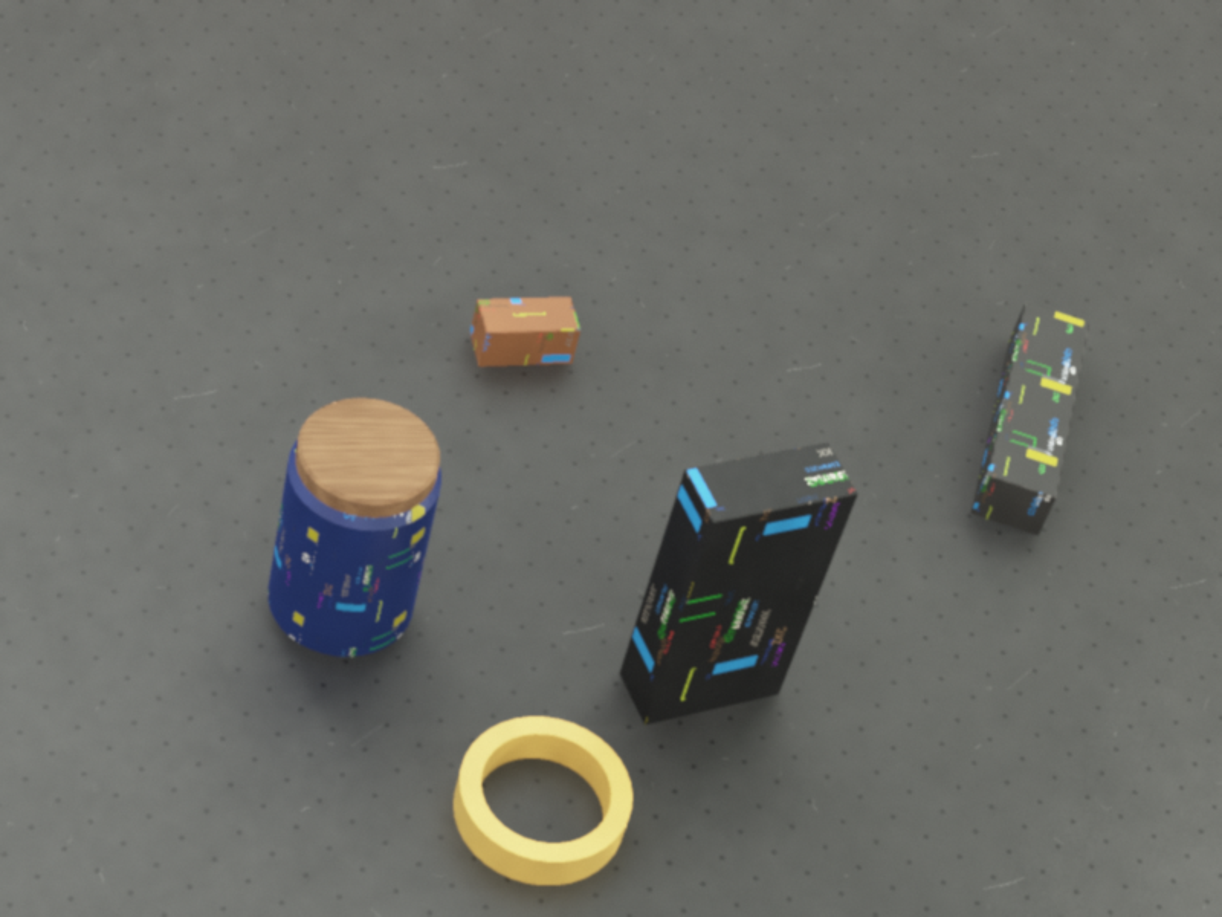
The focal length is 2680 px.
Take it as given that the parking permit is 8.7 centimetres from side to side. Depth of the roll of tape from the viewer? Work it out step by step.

True size ≈ 9.8 cm
Edges: (461, 774), (623, 828)
Apparent size = √((623 − 461)² + (828 − 774)²) = 171 px
Distance from the camera = focal length × true size / apparent size = 2680 × 9.8 / 171 = 153.6 cm
